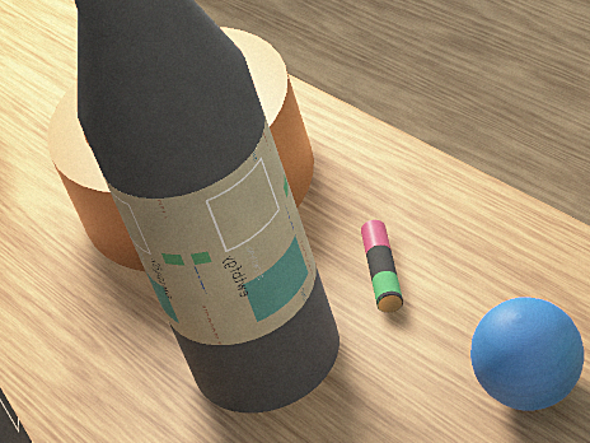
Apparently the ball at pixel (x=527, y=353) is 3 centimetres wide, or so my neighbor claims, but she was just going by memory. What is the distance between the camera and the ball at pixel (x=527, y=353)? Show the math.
Real size ≈ 3.9 cm
Edge pixels: (471, 353), (584, 353)
Size in pixels = 584 - 471 = 113 px
Focal length ≈ 1480 px
Depth = focal length · real size / size in pixels = 1480 · 3.9 / 113 = 51.1 cm
